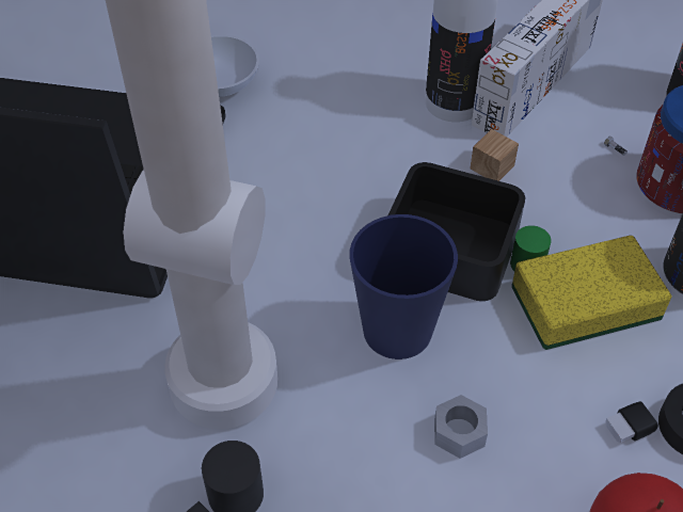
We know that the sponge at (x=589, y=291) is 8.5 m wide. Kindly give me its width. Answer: I think there's been a mix-up: it looks like 0.076 m, not 8.5 m.
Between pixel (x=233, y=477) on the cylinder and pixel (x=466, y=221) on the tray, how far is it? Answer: Roughly 0.337 m in a straight line.
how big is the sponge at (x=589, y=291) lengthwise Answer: About 0.115 m, I think.
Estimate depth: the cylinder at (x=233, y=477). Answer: Close to 0.701 m.
